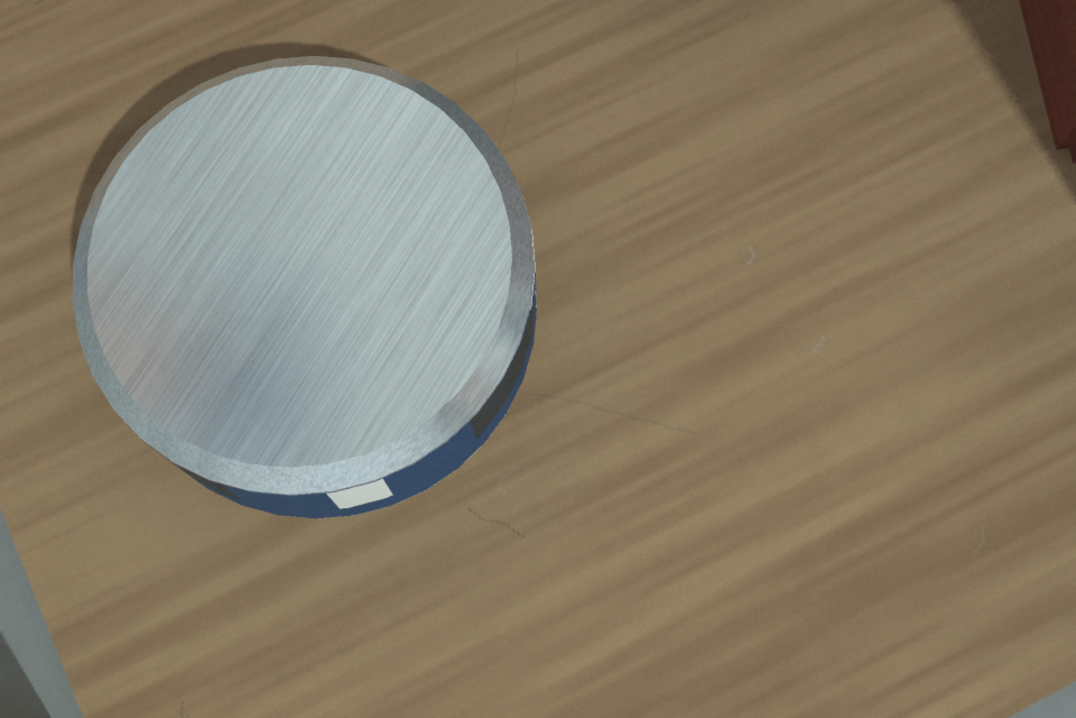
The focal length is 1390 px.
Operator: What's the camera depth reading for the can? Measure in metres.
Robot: 0.249 meters.
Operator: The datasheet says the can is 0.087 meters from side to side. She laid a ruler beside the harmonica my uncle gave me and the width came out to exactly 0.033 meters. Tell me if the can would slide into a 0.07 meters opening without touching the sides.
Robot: No.
